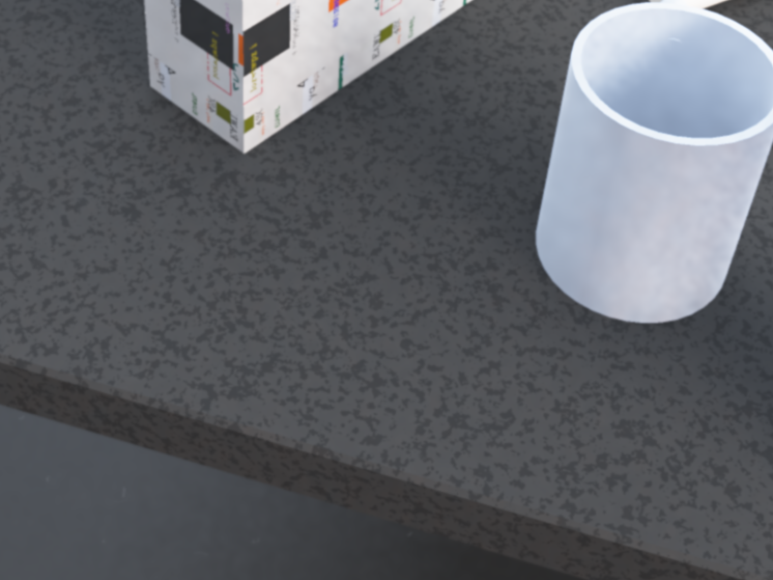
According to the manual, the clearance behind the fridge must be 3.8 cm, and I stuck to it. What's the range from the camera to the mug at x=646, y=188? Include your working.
True span ≈ 11.3 cm
Endpoints: (597, 311), (702, 9)
Apparent span = √((702 - 597)² + (311 - 9)²) = 320 px
Focal length ≈ 1420 px
Distance = focal length · true span / apparent span = 1420 · 11.3 / 320 = 50.1 cm
